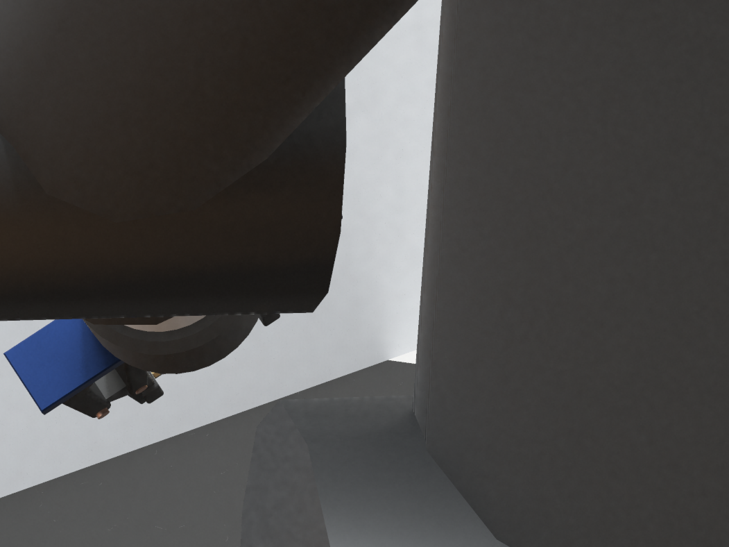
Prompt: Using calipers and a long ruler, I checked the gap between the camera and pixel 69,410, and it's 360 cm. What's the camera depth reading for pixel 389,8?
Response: 31.9 cm.

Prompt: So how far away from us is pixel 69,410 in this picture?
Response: 360 cm.

